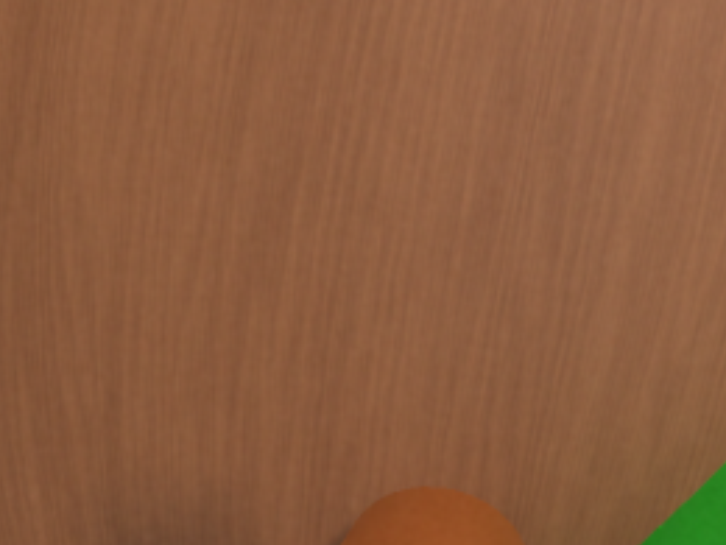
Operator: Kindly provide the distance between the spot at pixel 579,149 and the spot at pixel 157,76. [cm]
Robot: 10.2
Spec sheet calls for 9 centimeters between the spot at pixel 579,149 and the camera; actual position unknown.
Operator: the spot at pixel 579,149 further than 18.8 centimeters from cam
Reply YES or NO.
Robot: NO
